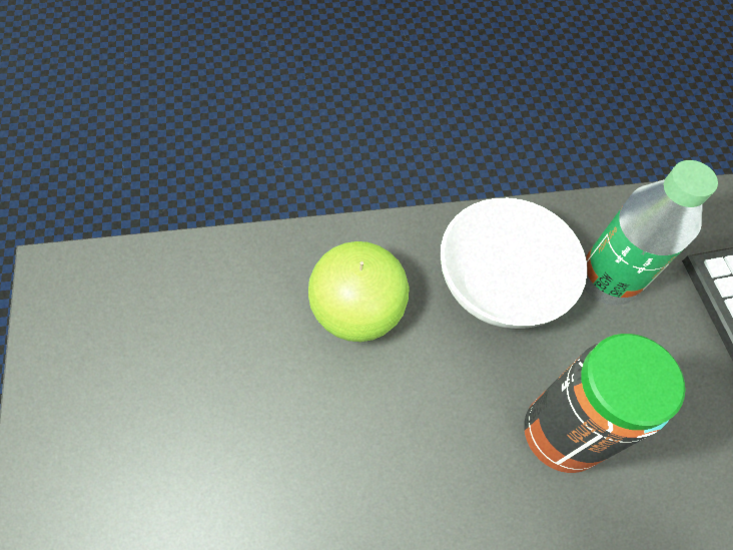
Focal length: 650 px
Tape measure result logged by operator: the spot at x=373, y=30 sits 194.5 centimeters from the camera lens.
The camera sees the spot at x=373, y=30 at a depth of 194.5 centimeters.
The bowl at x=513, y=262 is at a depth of 59.8 centimeters.
